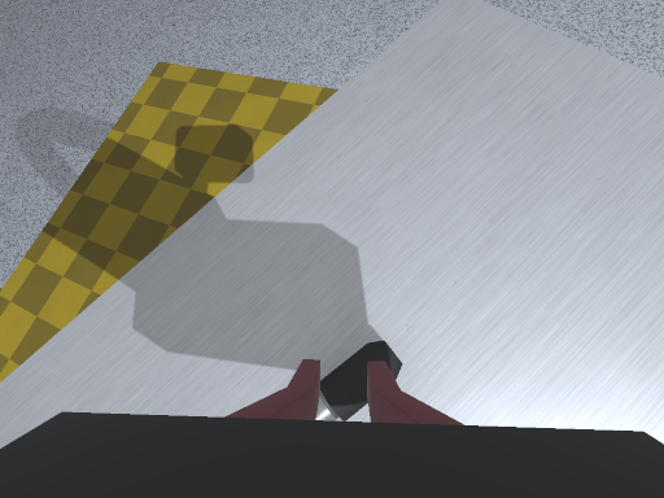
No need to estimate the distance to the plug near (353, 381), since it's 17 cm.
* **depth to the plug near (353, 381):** 17 cm
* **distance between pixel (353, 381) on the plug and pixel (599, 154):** 20 cm
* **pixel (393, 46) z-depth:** 28 cm
